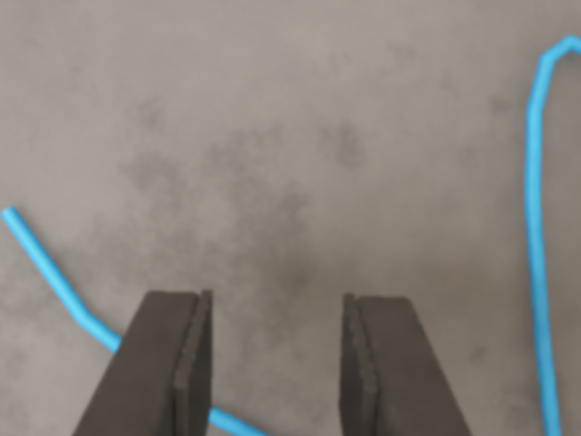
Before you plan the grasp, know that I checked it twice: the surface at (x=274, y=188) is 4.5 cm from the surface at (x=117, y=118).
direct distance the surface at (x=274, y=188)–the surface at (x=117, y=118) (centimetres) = 4.5
